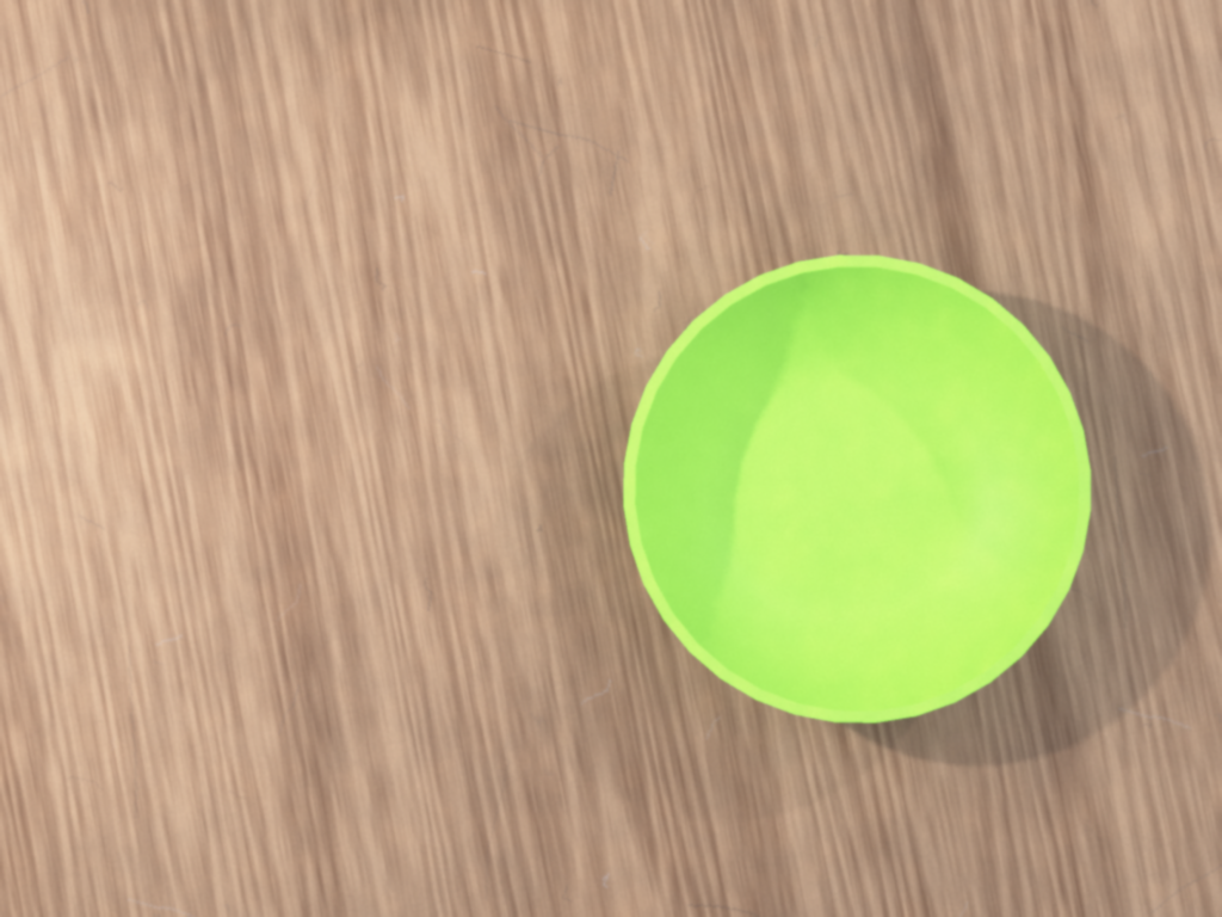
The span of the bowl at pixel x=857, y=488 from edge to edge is 12.6 cm.
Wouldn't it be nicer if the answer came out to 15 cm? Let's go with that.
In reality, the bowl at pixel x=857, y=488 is 12.6 cm wide.
